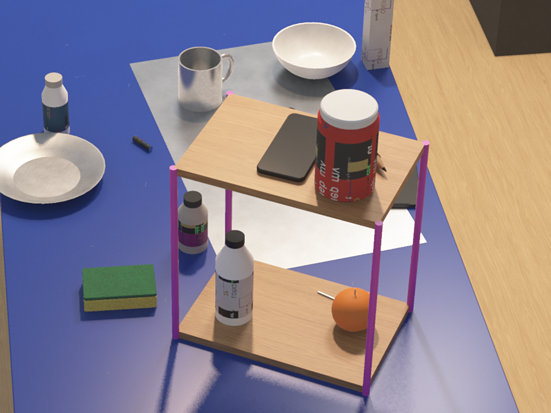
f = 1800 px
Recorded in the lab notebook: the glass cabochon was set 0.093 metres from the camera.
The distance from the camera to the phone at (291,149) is 2.62 metres.
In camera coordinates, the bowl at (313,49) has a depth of 3.42 metres.
